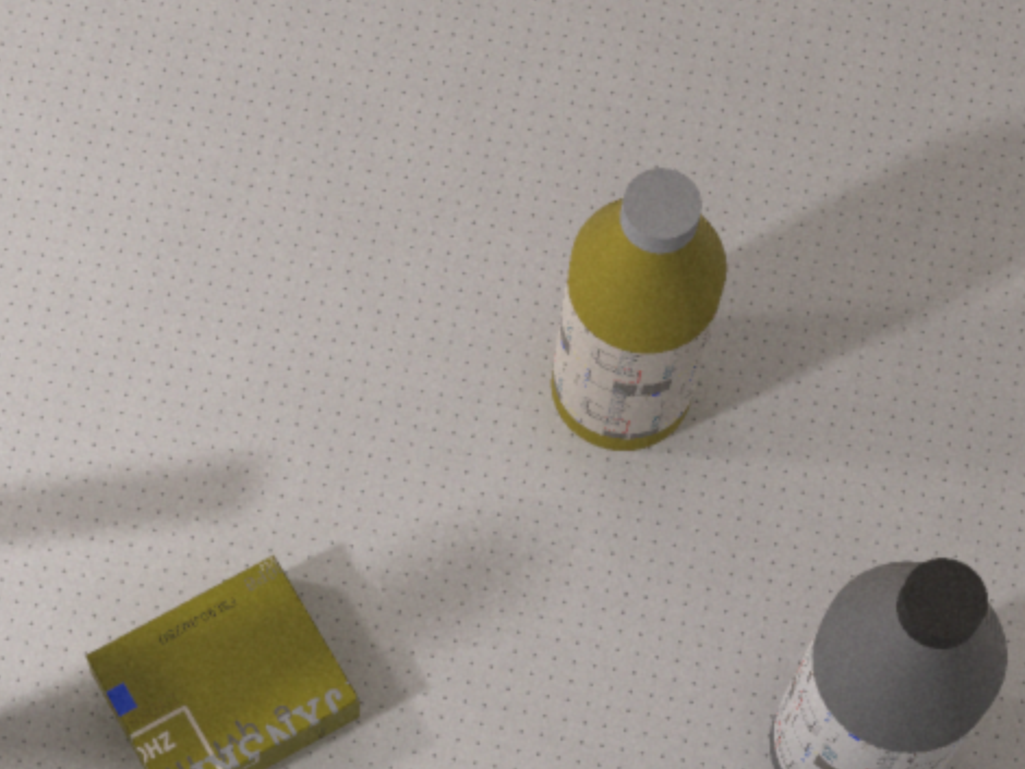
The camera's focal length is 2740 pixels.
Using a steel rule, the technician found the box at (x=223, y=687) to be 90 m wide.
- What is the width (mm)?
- 90 m can't be right. It looks like about 90 mm.
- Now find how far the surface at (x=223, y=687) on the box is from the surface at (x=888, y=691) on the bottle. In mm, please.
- Around 283 mm
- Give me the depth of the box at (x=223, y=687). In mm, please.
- Around 1137 mm
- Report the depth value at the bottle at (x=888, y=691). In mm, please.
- Around 1001 mm
